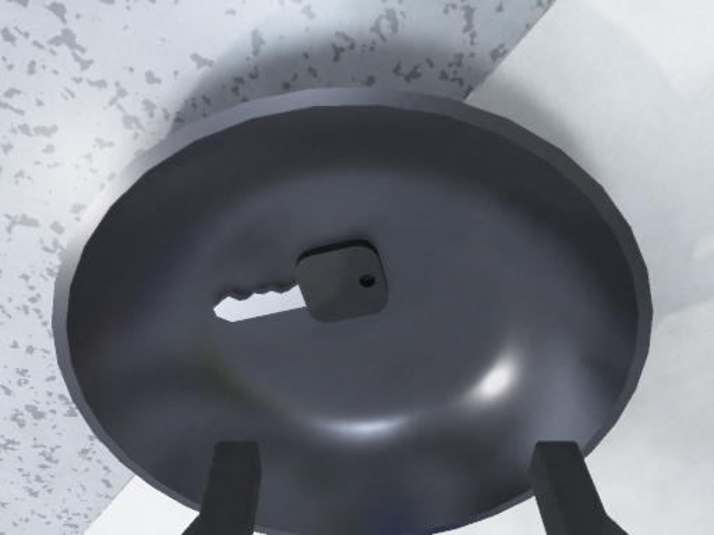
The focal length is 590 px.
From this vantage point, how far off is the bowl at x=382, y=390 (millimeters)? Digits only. 172
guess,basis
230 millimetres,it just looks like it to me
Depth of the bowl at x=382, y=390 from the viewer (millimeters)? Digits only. 172
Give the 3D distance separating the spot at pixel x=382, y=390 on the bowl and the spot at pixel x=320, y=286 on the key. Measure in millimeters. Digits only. 43
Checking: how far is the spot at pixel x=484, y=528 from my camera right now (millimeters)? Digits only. 216
